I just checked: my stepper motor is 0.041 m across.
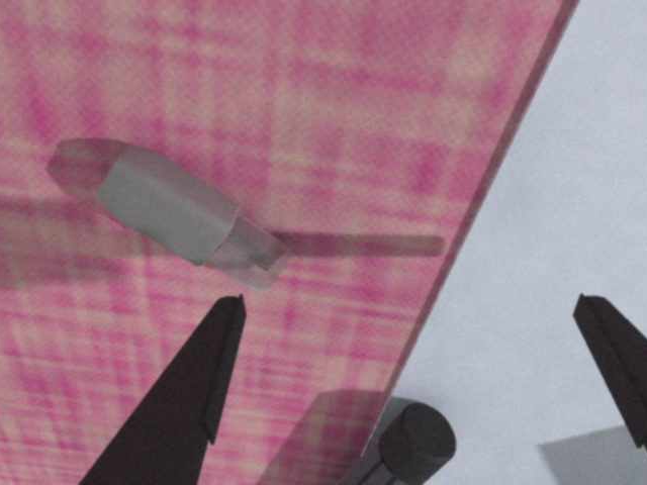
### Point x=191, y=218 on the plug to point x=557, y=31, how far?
0.077 m.

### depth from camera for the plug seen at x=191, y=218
0.101 m.

